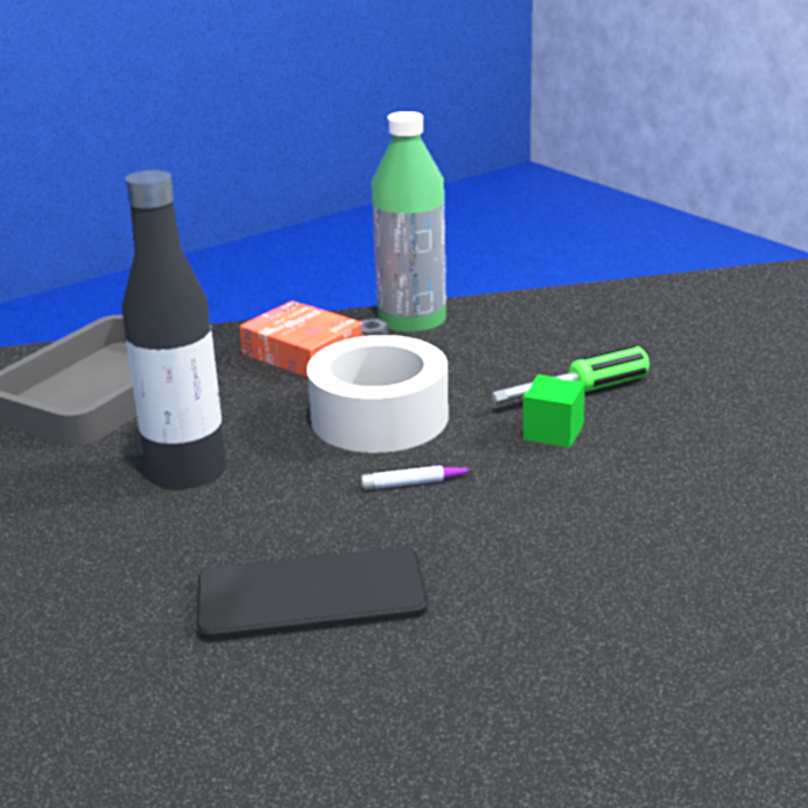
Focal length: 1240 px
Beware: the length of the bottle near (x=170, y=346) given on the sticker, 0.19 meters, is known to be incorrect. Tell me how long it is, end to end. 0.235 meters
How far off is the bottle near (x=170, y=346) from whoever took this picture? 0.863 meters
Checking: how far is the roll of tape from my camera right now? 0.943 meters
